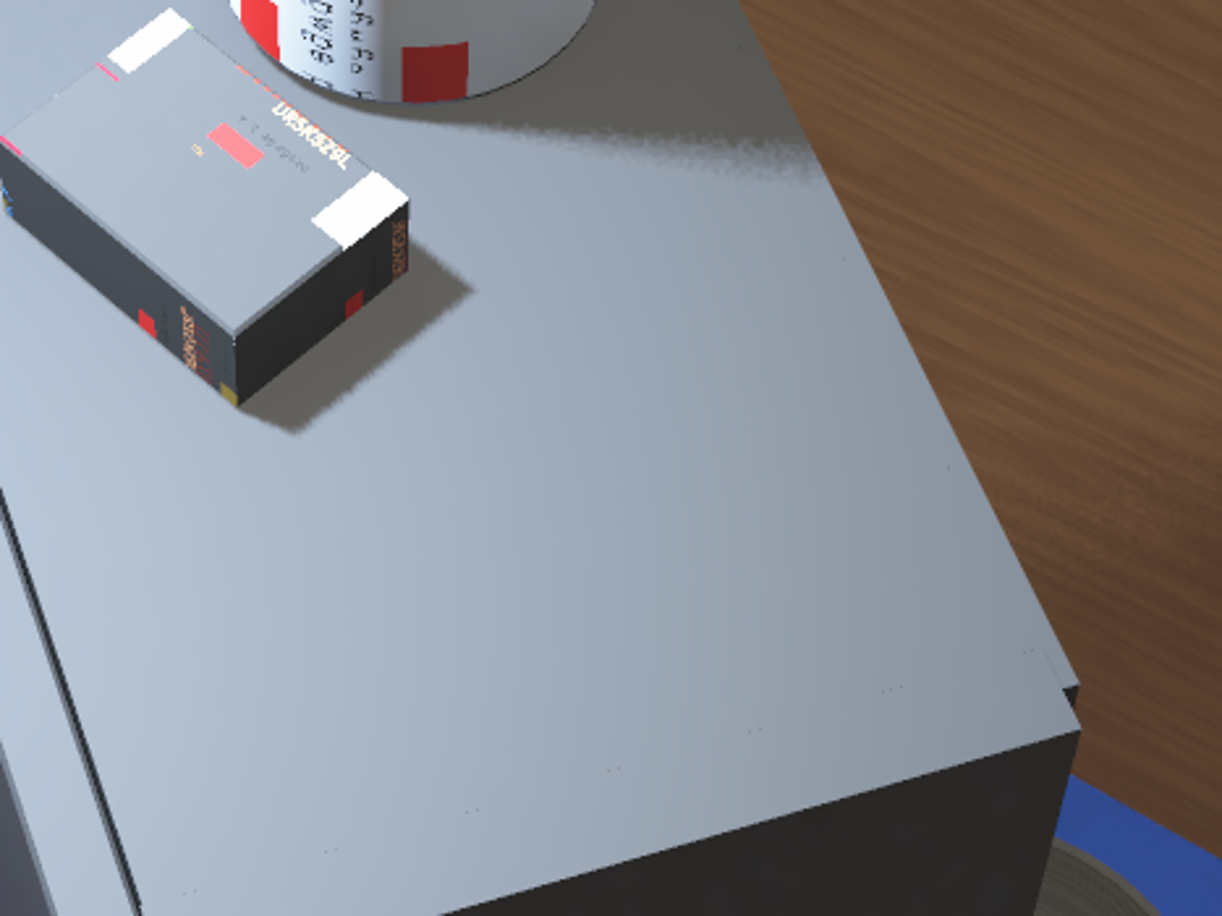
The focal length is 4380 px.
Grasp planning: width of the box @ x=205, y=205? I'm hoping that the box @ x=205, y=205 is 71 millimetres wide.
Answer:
67 millimetres
